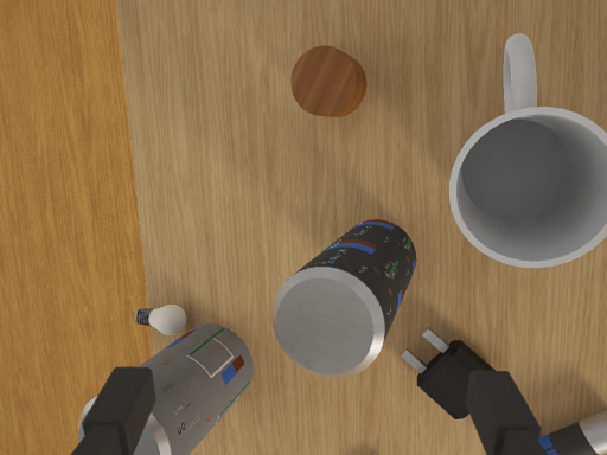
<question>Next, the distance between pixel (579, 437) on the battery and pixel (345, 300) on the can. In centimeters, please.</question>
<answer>I get 20.3 cm.</answer>
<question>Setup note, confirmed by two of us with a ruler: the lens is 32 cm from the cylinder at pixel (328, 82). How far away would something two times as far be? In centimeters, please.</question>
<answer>That comes to 64 cm.</answer>
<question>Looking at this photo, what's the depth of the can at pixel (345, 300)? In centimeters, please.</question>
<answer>22.7 cm.</answer>
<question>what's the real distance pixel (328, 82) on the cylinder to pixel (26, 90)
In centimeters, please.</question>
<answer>Straight line: 143.5 cm.</answer>
